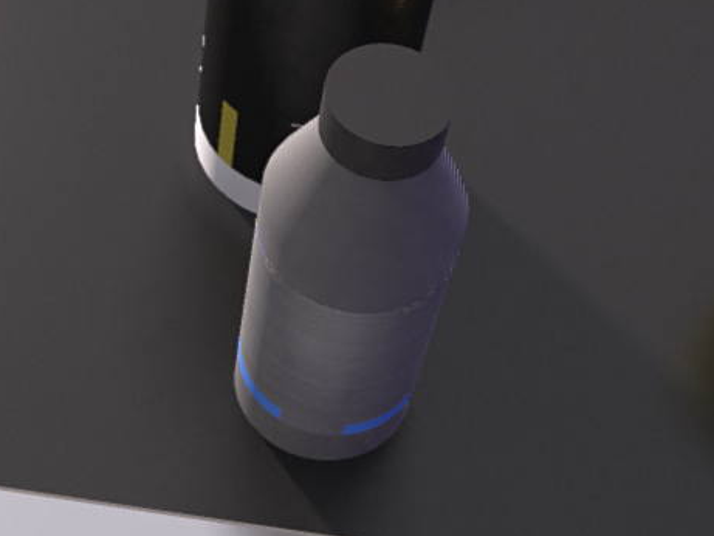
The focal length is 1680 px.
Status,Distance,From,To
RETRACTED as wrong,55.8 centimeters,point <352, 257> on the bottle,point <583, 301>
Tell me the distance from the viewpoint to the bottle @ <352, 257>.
39.6 centimeters
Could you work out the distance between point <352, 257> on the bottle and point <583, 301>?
14 centimeters
